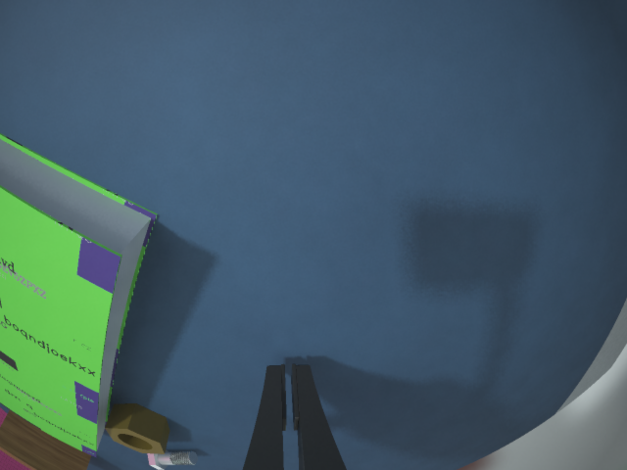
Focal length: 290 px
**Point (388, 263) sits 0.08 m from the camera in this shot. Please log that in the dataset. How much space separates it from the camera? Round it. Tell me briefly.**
Along the camera's viewing axis, point (388, 263) is 0.08 m out.

